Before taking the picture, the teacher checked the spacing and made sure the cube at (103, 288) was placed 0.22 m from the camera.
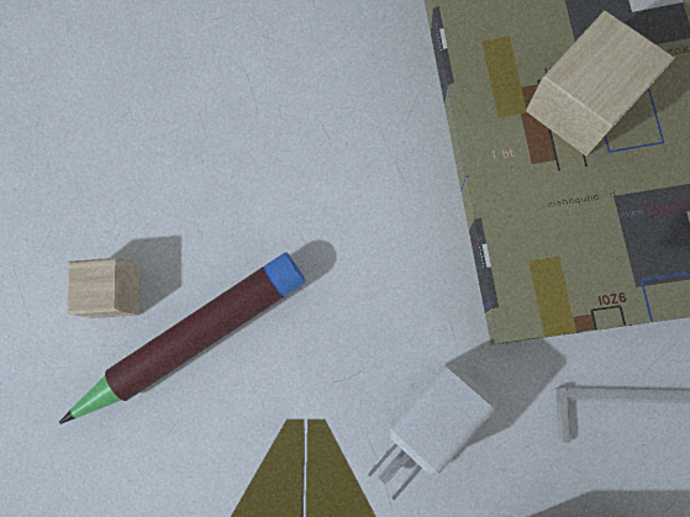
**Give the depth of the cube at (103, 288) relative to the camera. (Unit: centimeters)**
22 centimeters

